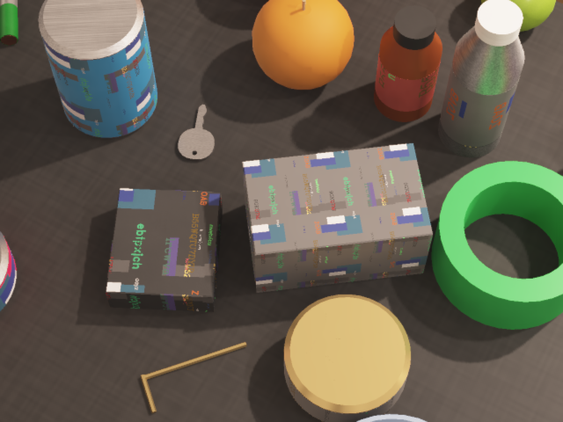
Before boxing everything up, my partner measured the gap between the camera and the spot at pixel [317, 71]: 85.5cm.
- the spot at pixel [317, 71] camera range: 85.5cm
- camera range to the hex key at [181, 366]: 78.8cm
